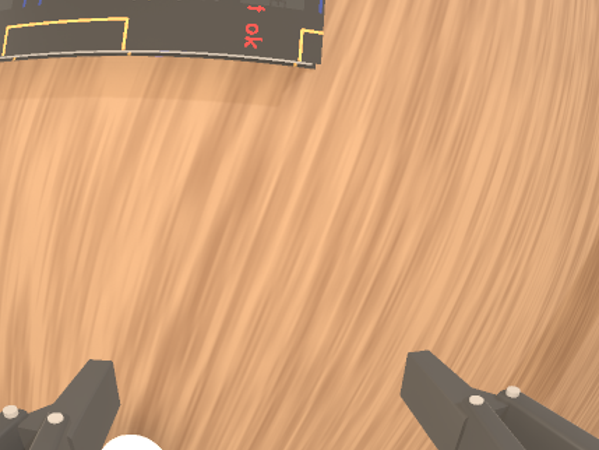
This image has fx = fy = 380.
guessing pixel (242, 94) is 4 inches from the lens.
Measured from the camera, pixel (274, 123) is 6 inches away.
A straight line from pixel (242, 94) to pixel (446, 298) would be 6 inches long.
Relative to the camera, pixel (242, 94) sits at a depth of 6 inches.
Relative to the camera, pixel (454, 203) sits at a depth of 7 inches.
